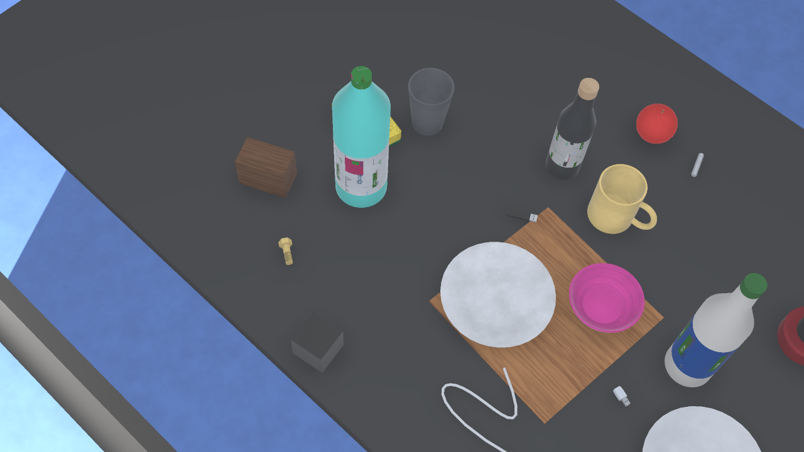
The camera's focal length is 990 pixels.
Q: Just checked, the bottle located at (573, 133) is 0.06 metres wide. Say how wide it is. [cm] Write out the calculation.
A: Real span = 6.0 cm (your figure)
There's nothing to calculate: the width is 6.0 cm.
